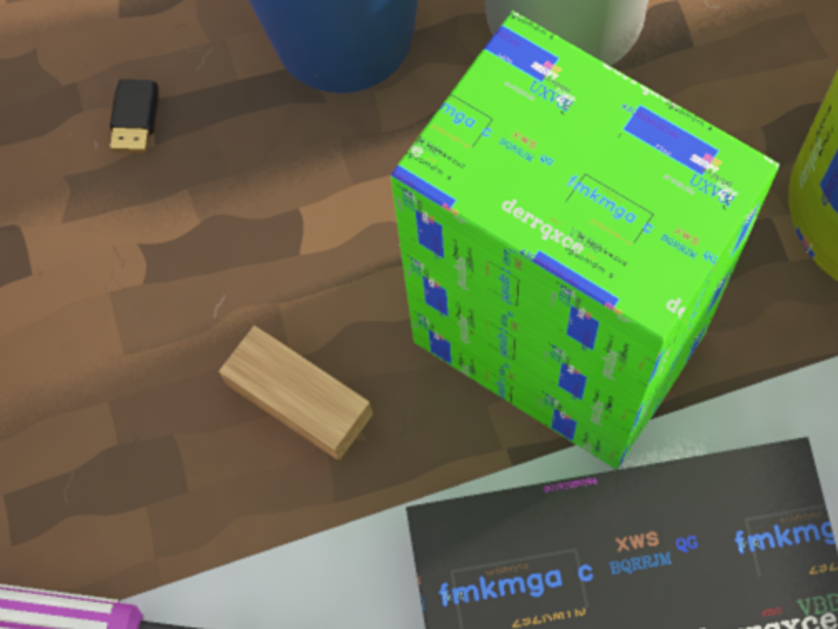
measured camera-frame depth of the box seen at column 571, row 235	43cm
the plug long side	3cm
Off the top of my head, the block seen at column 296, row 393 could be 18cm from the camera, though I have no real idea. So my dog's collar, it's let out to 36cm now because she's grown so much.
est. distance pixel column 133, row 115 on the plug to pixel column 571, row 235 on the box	25cm
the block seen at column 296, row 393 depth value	56cm
